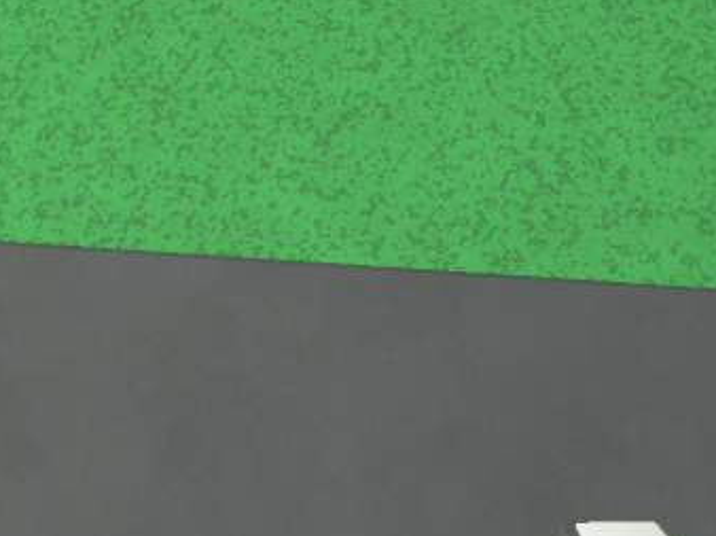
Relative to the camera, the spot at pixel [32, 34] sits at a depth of 49 inches.
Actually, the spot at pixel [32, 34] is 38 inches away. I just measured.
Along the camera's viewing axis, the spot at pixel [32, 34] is 38 inches out.
